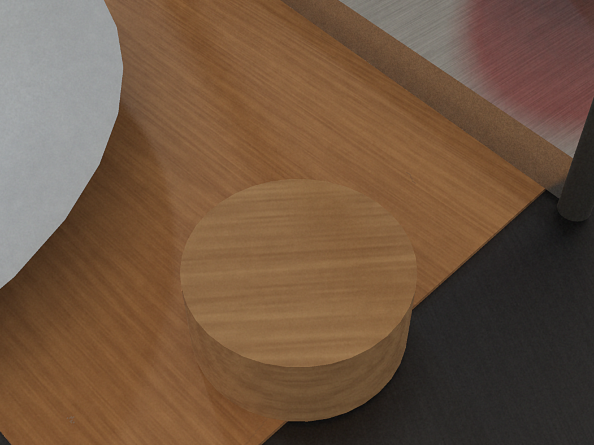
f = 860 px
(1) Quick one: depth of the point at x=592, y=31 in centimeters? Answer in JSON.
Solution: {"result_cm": 24.2}
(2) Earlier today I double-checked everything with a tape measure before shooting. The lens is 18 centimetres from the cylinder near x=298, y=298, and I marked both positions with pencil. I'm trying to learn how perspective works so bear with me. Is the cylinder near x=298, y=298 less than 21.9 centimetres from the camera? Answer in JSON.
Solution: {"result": true}
